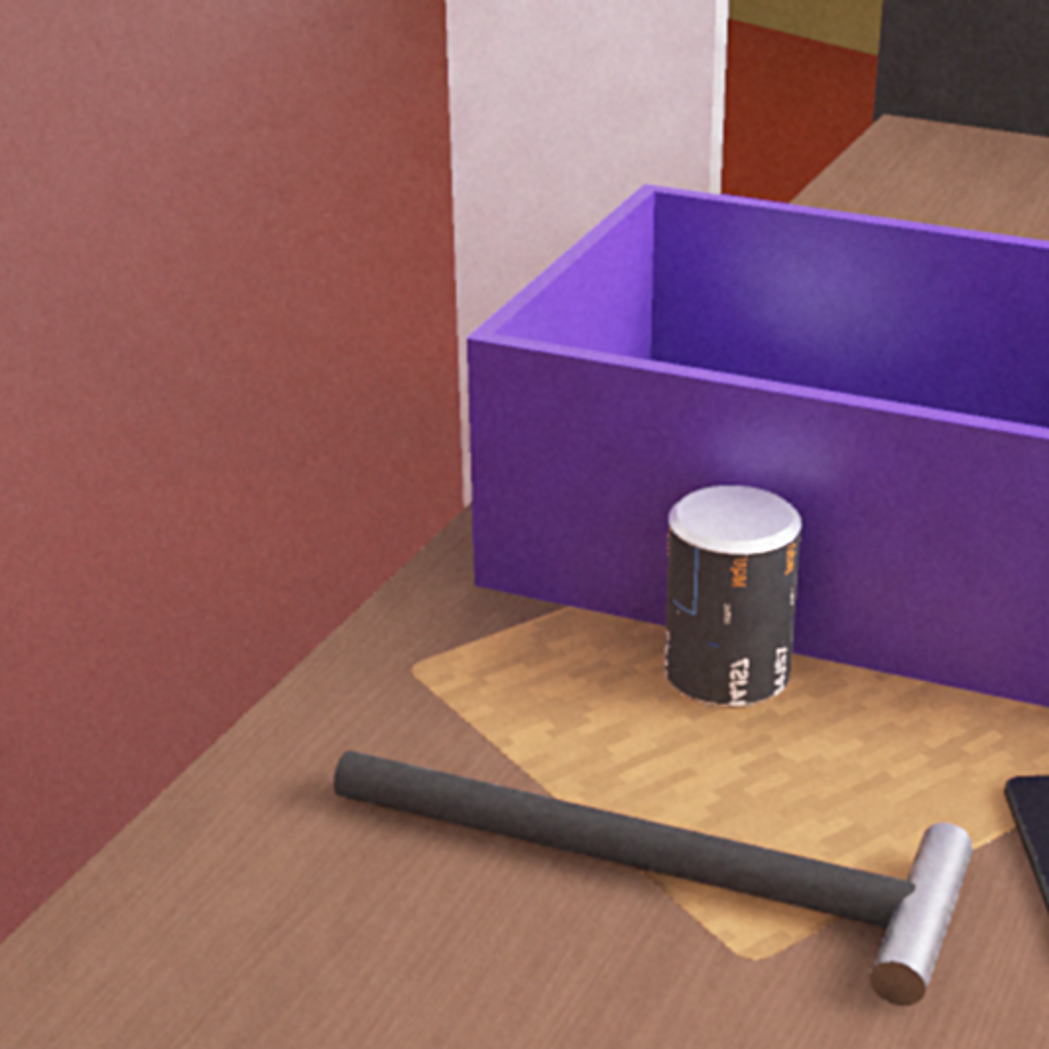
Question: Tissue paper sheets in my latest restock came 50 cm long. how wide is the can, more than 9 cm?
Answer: No

